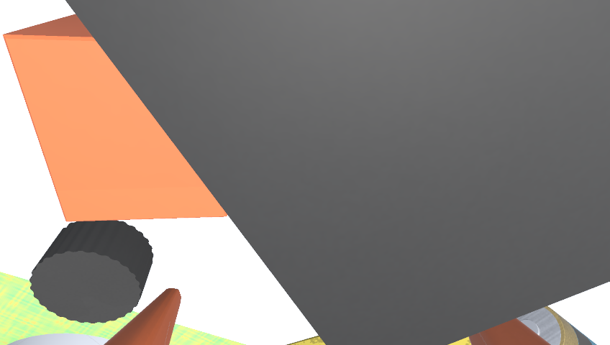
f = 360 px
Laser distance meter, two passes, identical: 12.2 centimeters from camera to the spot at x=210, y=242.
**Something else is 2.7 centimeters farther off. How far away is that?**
14.9 centimeters

